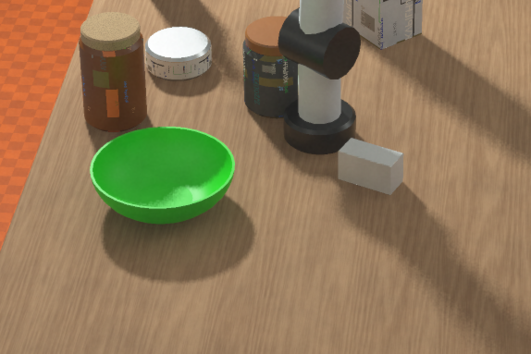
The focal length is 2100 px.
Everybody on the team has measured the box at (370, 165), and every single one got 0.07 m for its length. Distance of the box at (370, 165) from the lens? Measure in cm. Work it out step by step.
Real size ~ 7.0 cm, as given
Edges: (337, 156), (403, 176)
Apparent size = sqrt((403 - 337)**2 + (176 - 156)**2) = 69 px
Distance = focal length * real size / apparent size = 2100 * 7.0 / 69 = 213.0 cm
